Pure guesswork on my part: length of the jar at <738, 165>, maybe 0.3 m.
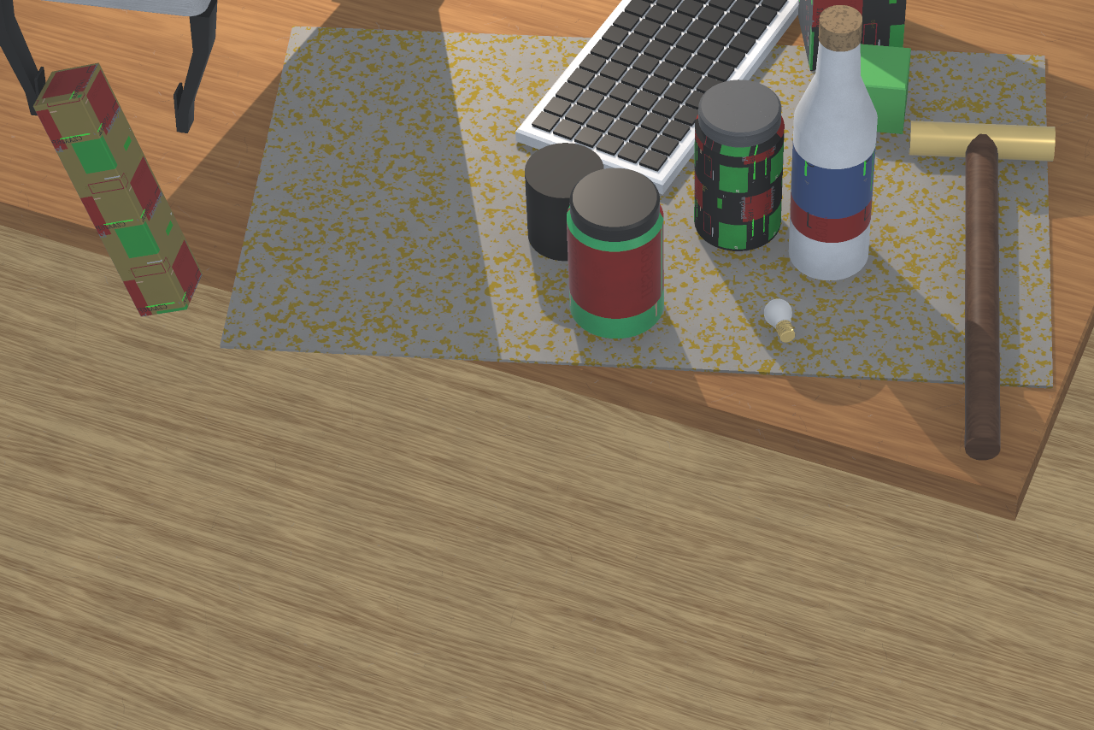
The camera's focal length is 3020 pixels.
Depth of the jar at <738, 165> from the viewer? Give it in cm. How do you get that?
Physical size ≈ 13.2 cm
Edge pixels: (737, 250), (740, 80)
Size in the image = √((740 - 737)² + (250 - 80)²) = 170 px
Distance = focal length × physical size / size in the image = 3020 × 13.2 / 170 = 234.5 cm
